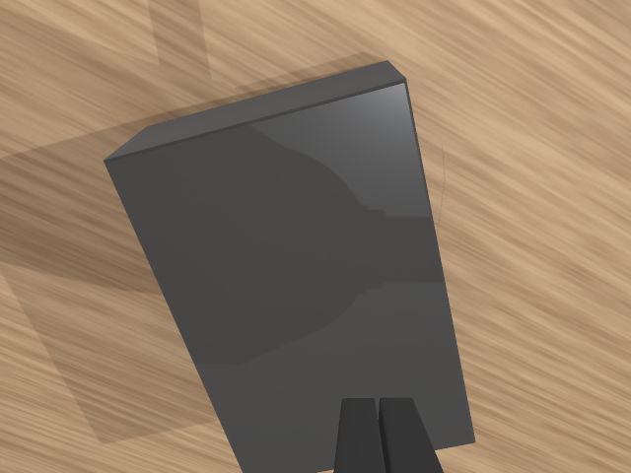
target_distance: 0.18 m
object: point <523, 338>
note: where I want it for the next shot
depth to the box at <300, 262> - 0.158 m
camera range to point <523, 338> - 0.22 m
